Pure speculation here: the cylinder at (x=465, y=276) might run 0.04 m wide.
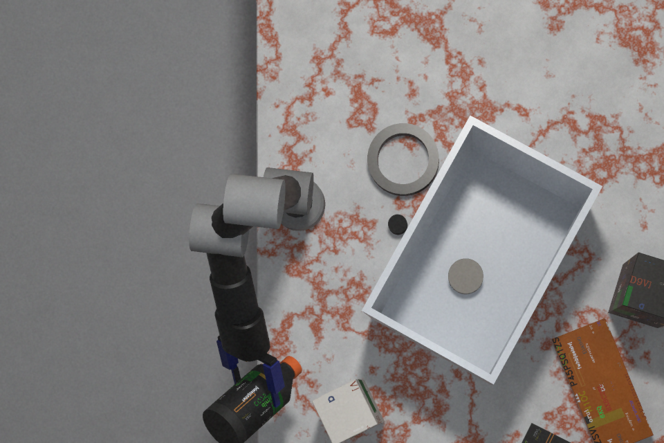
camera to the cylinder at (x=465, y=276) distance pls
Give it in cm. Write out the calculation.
True size ~ 5.0 cm
Edge pixels: (448, 276), (483, 276)
Size in the image = 483 - 448 = 35 px
Focal length ~ 1560 px
Distance from the camera = focal length * true size / size in the image = 1560 * 5.0 / 35 = 222.9 cm
